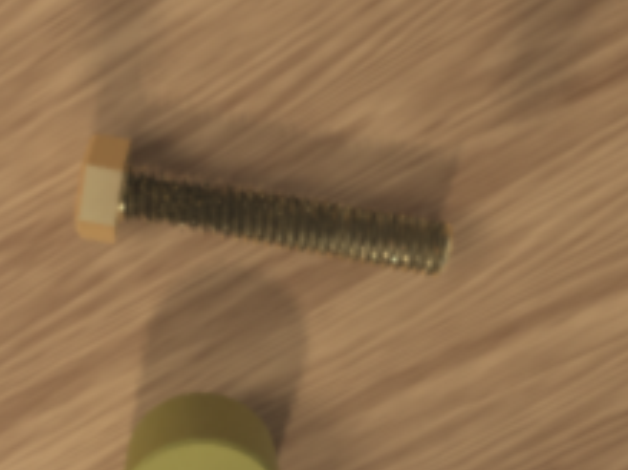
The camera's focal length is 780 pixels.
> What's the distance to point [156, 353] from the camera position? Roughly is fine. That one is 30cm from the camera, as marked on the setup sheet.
30cm
